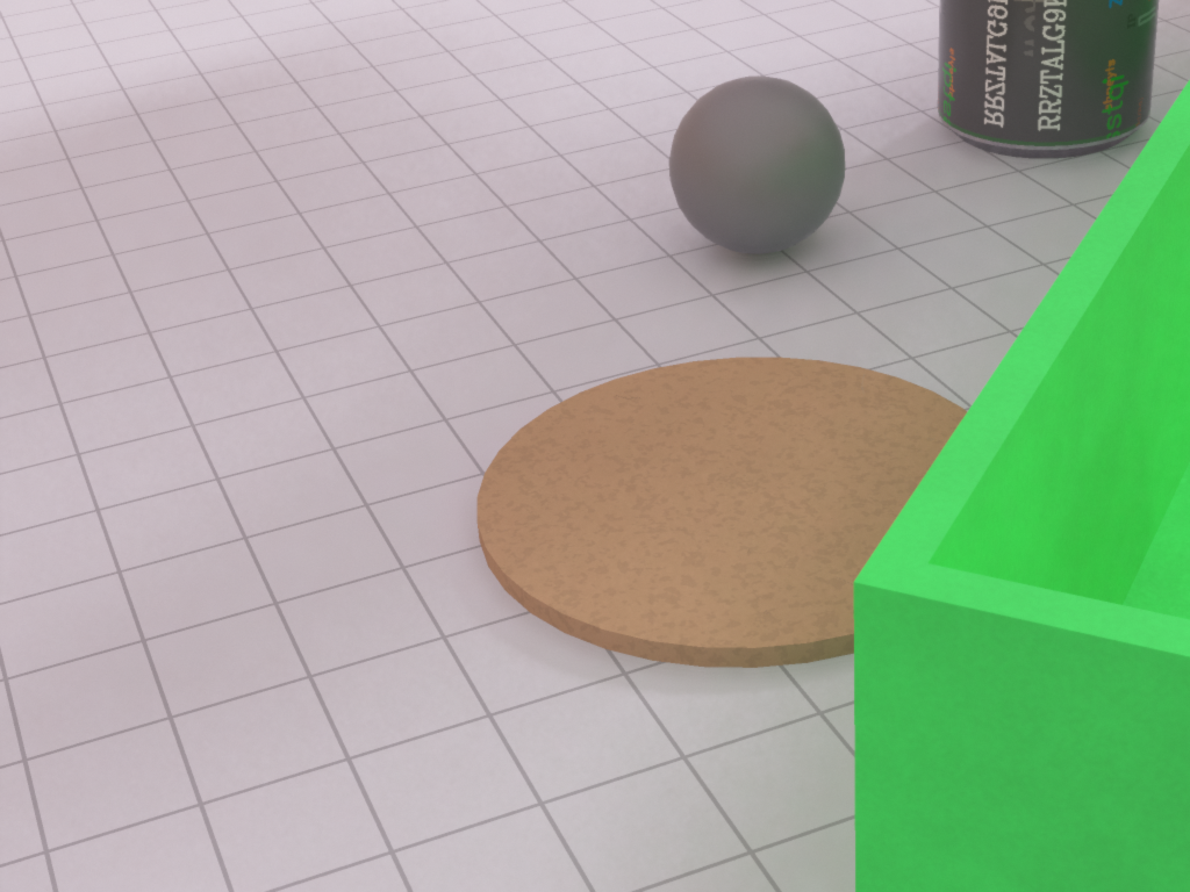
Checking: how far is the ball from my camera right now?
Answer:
About 422 mm.
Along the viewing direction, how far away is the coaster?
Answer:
The depth is 351 mm.
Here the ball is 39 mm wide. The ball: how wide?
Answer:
39 mm, as you mentioned.
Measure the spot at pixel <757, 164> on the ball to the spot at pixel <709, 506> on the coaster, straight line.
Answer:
It comes to 104 mm.
